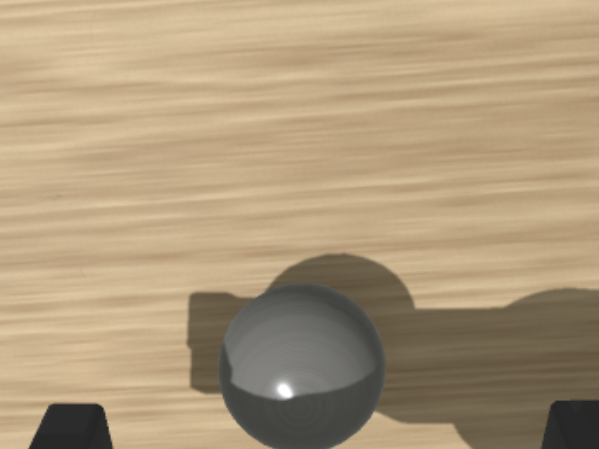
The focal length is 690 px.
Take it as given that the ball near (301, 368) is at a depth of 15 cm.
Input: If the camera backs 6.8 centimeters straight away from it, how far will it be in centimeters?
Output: 21.8 centimeters.
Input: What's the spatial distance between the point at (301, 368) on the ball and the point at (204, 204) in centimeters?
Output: Approximately 5.6 centimeters.
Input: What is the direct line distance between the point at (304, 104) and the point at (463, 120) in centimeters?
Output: Approximately 4.1 centimeters.
